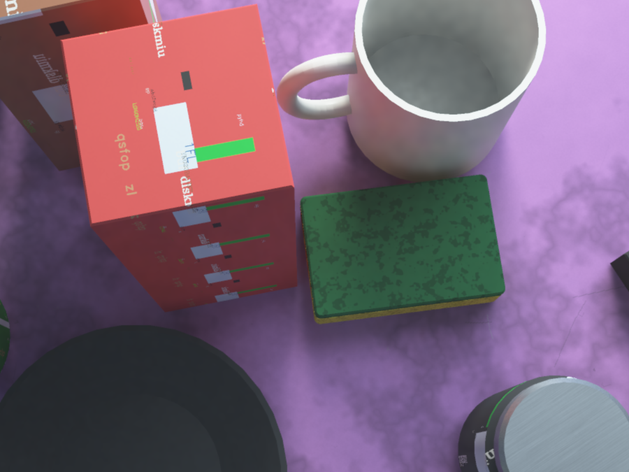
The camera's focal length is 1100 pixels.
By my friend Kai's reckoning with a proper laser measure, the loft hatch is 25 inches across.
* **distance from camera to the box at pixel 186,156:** 14.5 inches
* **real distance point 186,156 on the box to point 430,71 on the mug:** 9.8 inches
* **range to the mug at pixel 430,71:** 23.1 inches
